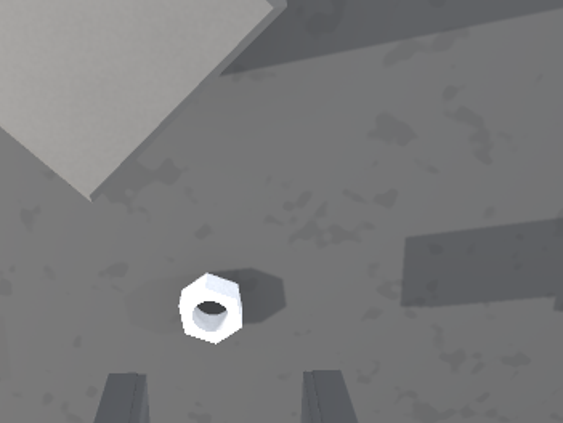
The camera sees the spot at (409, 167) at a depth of 18.2 centimeters.
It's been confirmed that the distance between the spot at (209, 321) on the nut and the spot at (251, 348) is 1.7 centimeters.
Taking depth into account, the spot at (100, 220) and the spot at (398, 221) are 8 centimeters apart.
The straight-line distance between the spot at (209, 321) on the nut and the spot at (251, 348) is 1.7 centimeters.
